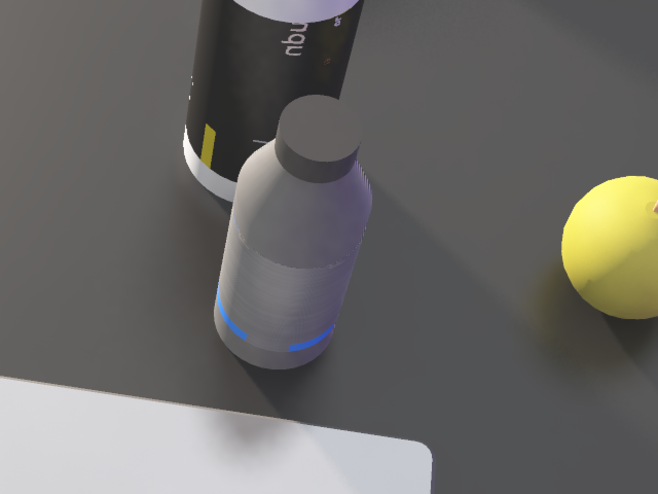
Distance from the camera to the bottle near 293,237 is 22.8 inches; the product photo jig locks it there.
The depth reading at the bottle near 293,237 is 22.8 inches.
